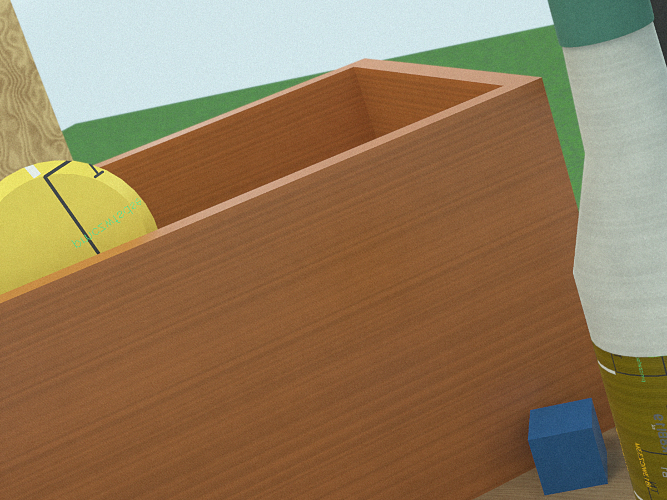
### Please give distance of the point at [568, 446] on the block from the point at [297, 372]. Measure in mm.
123

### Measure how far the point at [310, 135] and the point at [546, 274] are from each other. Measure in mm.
198

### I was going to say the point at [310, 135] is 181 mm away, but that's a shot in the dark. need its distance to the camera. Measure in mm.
748

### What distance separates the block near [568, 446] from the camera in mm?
581

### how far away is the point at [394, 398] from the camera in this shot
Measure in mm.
583

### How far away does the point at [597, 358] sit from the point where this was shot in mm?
449

